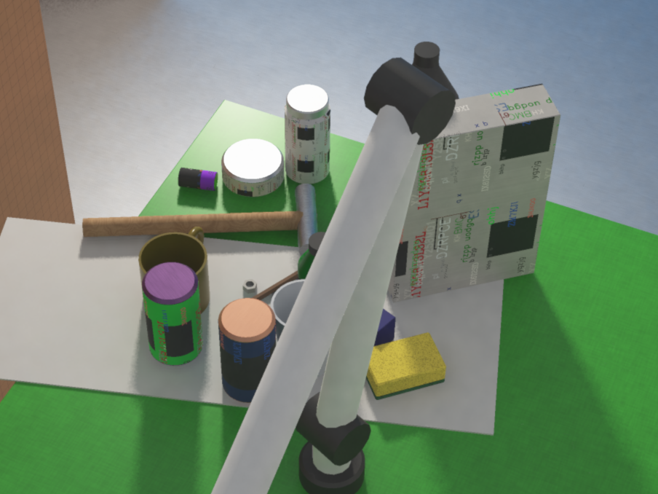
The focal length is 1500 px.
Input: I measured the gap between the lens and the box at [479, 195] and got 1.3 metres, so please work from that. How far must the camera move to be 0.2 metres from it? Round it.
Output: 1.1 metres
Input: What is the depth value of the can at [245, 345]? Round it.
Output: 1.2 metres
